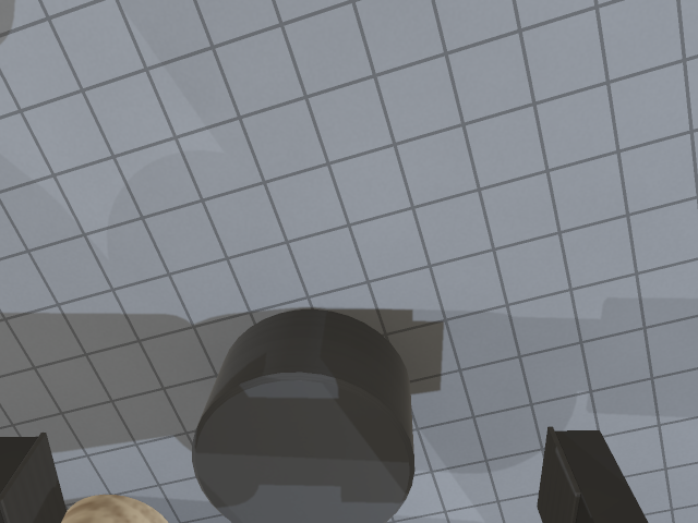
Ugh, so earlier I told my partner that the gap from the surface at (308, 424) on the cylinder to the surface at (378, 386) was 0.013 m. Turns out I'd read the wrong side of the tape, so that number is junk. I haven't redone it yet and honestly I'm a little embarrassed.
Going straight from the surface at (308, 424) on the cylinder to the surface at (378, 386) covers 0.015 m.
